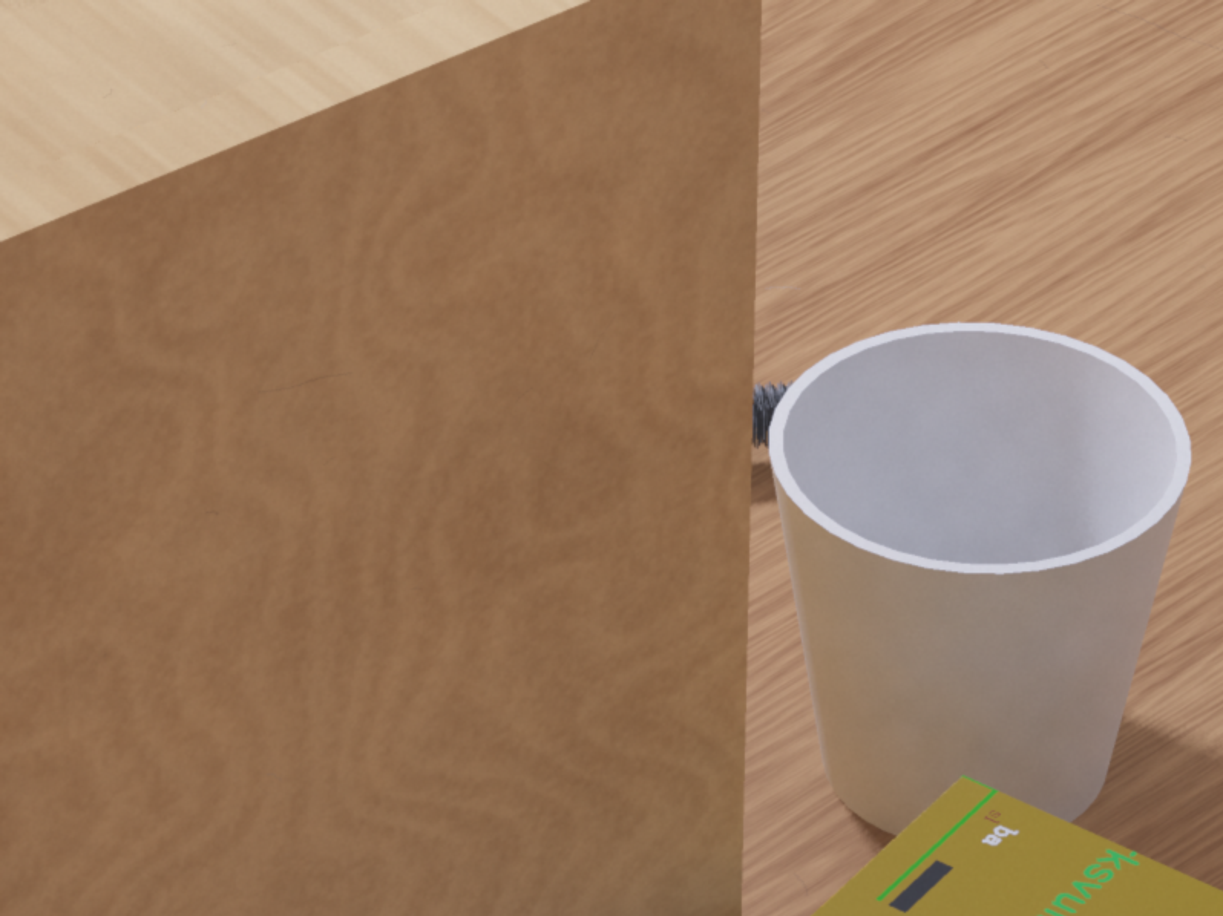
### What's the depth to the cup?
approx. 150 cm

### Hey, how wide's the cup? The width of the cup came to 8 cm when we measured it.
8 cm

